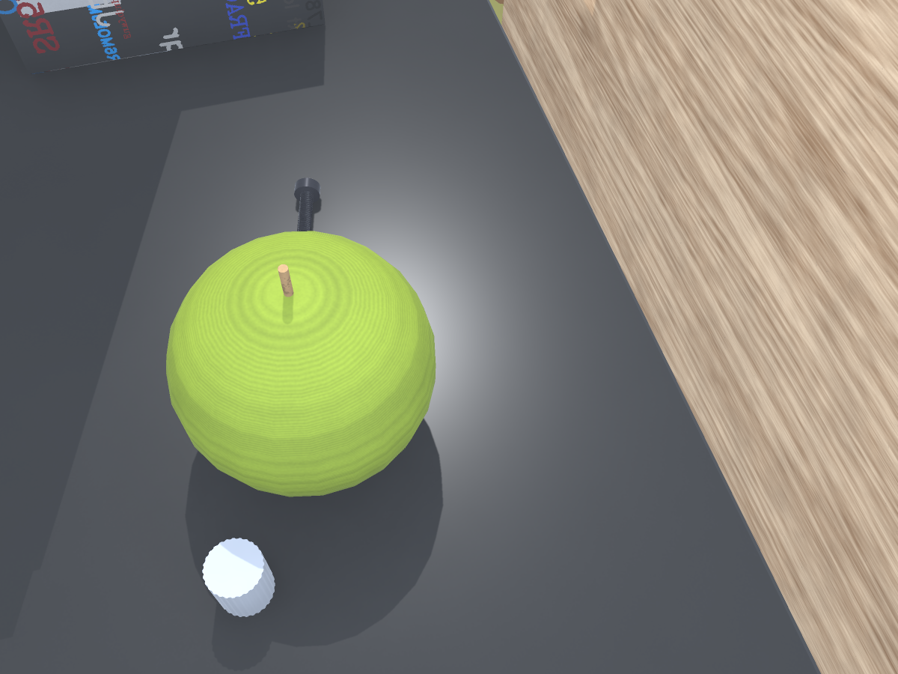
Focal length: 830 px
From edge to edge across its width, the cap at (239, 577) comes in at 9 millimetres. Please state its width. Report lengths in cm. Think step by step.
Physical span = 0.9 cm (your figure)
Answer: 0.9 cm
